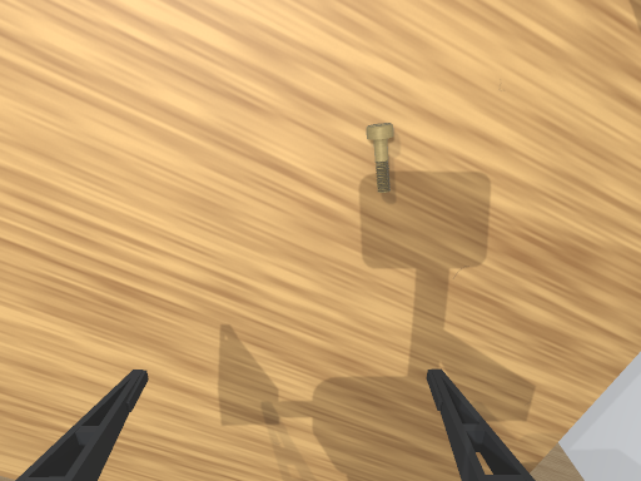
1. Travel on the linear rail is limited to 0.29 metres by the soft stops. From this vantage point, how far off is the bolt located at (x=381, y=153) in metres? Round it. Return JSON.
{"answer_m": 0.17}
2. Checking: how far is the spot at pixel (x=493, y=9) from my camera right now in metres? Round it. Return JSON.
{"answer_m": 0.16}
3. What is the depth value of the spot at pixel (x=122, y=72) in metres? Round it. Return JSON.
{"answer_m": 0.16}
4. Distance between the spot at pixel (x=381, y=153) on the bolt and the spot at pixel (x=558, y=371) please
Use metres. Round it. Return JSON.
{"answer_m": 0.17}
